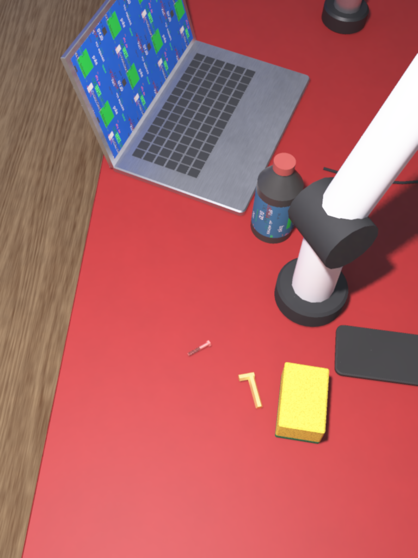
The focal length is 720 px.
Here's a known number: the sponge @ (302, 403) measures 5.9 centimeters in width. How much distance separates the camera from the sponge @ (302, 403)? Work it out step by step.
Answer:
Actual span = 5.9 cm (from the question)
Edge pixels: (279, 400), (326, 405)
Span in the image = sqrt((326 - 279)^2 + (405 - 400)^2) = 47 px
Depth = focal length * actual span / span in the image = 720 * 5.9 / 47 = 90.4 cm
